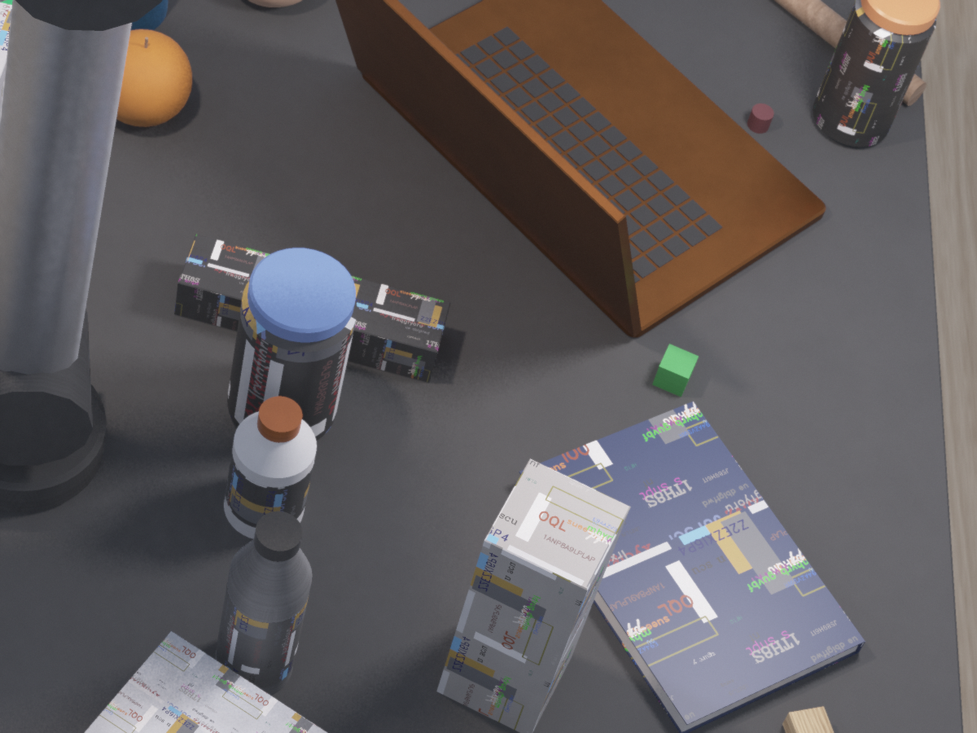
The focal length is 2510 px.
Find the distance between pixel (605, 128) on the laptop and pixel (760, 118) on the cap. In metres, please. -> 0.14 m
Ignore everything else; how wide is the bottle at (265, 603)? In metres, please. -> 0.05 m
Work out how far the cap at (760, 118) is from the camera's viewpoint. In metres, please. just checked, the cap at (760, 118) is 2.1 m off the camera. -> 2.1 m
